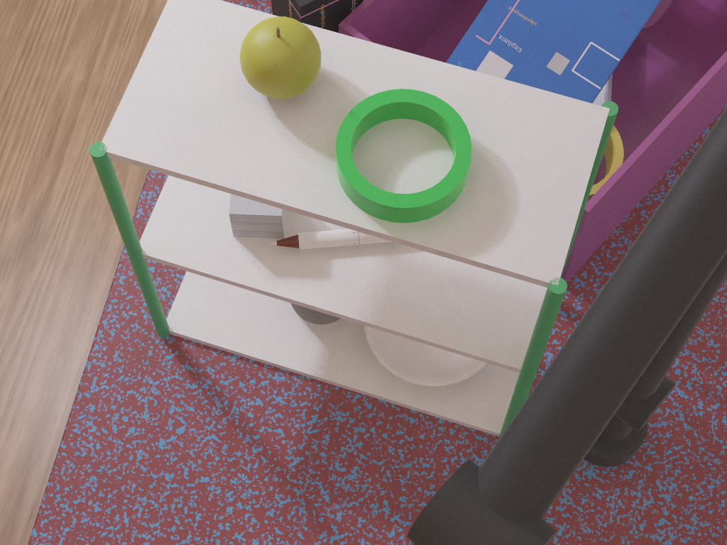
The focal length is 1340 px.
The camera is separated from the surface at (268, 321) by 1328 mm.
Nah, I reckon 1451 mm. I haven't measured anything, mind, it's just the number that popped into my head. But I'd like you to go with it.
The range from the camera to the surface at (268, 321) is 1328 mm.
